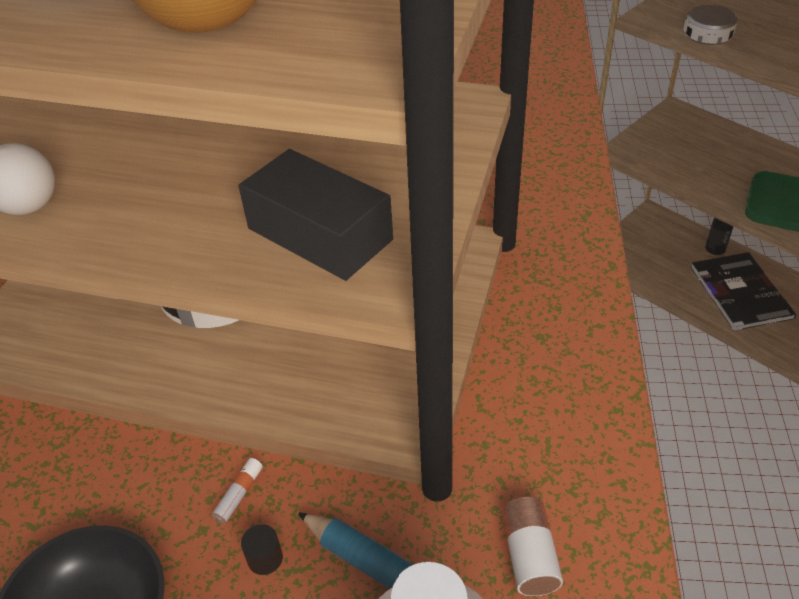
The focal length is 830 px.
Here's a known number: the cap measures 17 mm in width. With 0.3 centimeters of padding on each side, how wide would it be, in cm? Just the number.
2.3
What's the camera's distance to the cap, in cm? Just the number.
39.3
